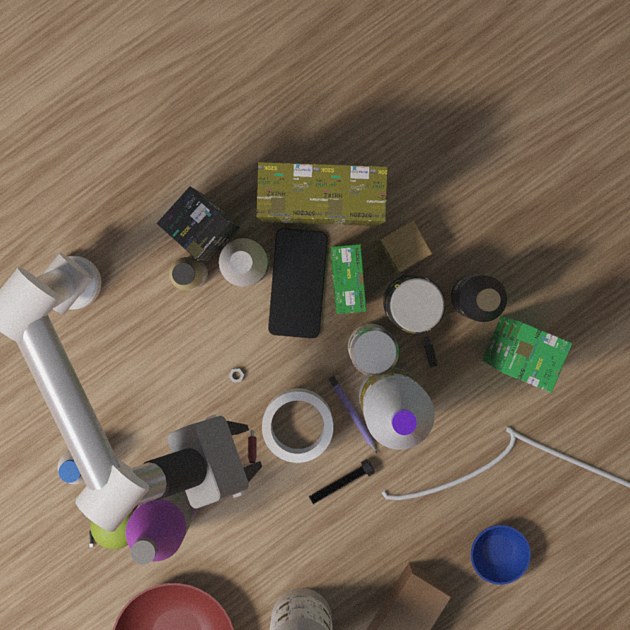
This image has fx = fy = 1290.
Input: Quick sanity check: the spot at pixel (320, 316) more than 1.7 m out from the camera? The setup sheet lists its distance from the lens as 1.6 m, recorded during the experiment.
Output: no
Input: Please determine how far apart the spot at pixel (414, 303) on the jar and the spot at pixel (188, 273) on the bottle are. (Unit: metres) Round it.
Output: 0.3 m
